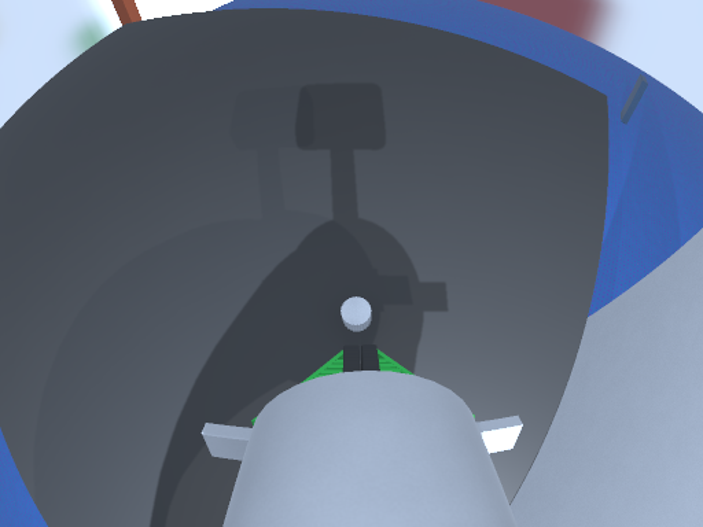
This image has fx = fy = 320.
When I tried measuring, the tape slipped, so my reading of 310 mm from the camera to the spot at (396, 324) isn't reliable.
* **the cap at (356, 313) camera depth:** 214 mm.
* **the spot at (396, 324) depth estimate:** 223 mm.
